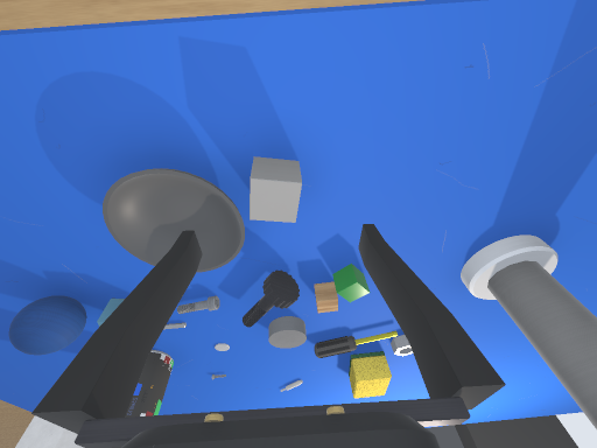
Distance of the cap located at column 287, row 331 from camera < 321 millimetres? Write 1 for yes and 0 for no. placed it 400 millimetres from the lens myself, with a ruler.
0

